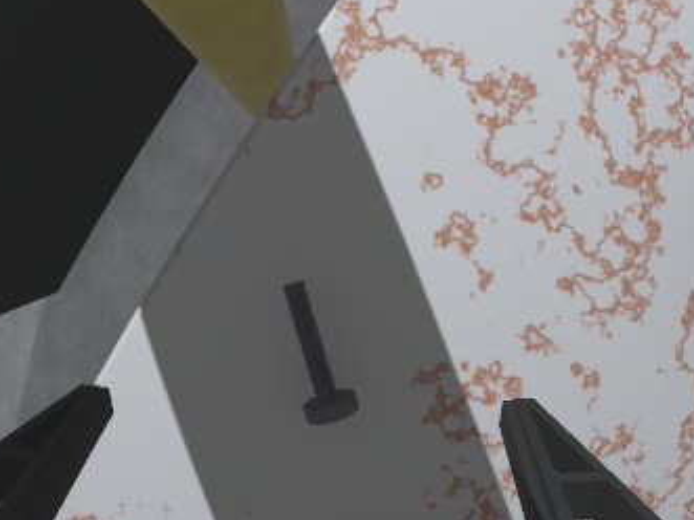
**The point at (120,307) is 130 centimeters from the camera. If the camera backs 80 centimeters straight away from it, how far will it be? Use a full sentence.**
Going by the figure you gave, it's 210 centimeters.

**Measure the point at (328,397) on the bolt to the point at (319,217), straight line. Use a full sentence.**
The segment joining the point at (328,397) on the bolt and the point at (319,217) has a length of 5.9 centimeters.

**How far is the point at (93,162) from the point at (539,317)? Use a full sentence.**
The segment joining the point at (93,162) and the point at (539,317) has a length of 97.2 centimeters.

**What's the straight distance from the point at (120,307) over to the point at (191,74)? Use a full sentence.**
Going straight from the point at (120,307) to the point at (191,74) covers 48.7 centimeters.

